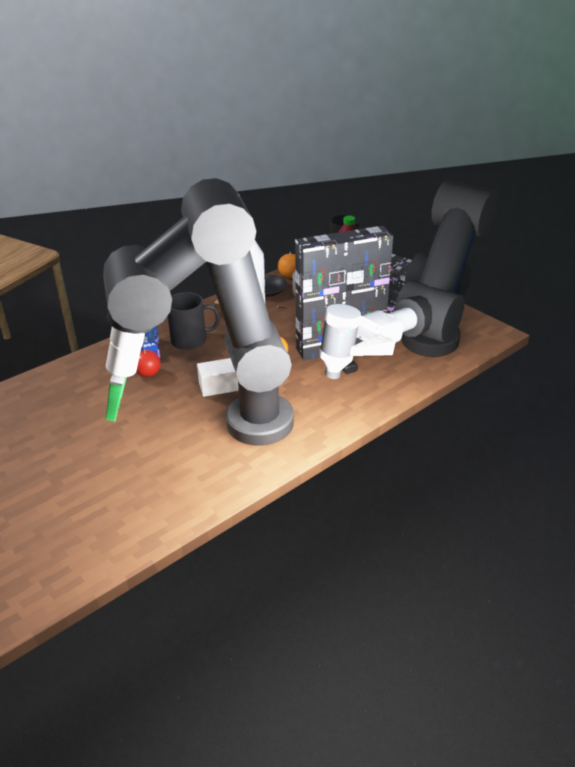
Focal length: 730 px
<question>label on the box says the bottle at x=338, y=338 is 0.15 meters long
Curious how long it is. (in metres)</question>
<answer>0.15 meters.</answer>
